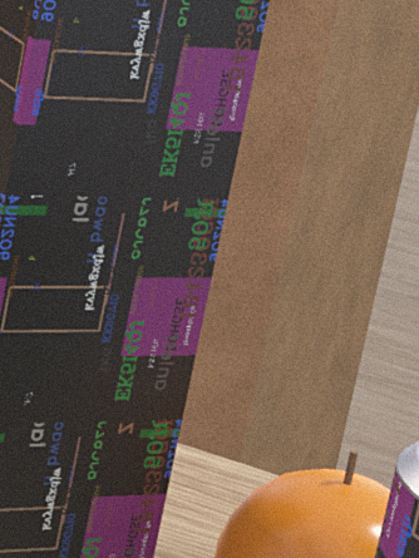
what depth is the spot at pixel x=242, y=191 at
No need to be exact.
228 cm
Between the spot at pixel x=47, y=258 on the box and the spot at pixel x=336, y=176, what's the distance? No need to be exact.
157 cm
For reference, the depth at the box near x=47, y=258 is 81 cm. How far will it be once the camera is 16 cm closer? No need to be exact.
65 cm
